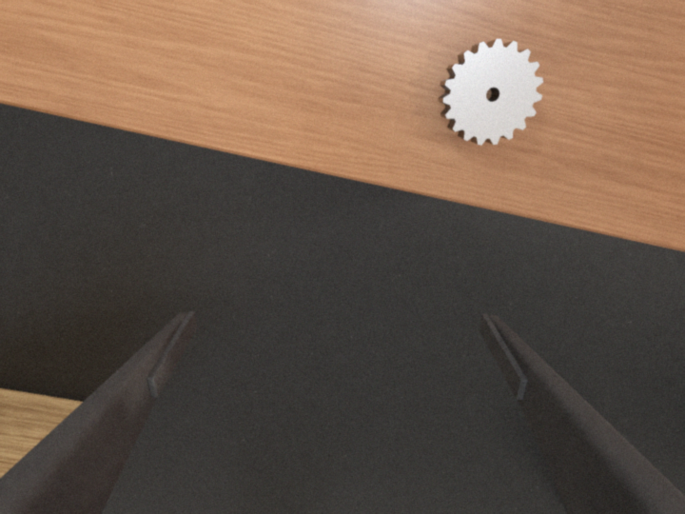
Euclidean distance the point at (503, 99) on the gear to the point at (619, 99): 6.9 cm
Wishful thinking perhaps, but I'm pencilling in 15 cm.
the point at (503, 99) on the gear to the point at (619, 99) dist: 6.9 cm
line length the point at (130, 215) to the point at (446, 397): 122.5 cm
